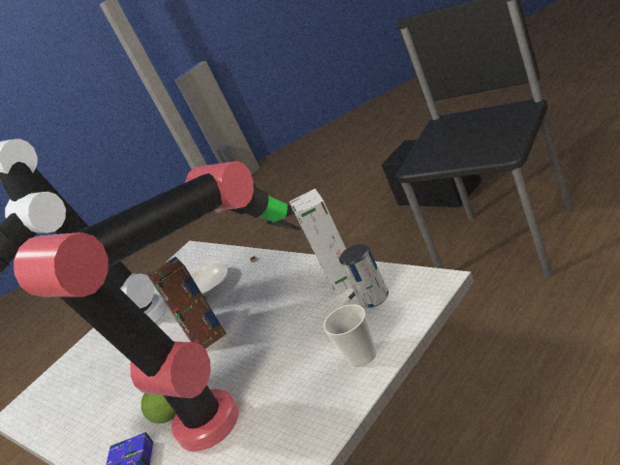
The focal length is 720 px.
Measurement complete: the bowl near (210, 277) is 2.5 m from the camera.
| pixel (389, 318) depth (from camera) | 1.9 m |
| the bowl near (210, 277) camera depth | 2.5 m |
